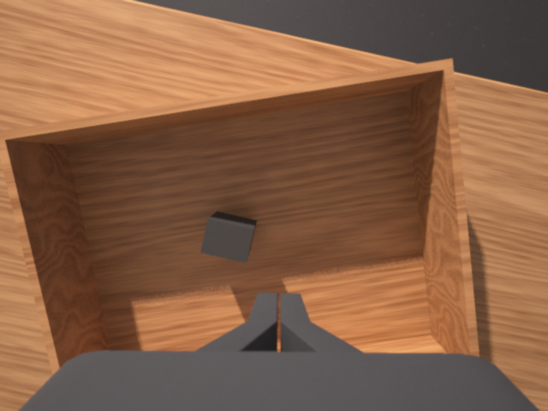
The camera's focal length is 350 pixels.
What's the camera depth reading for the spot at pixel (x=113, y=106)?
10.7 in.
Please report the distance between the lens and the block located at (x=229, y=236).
9.5 in.
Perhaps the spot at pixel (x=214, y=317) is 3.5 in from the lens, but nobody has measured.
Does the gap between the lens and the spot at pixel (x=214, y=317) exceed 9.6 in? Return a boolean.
True
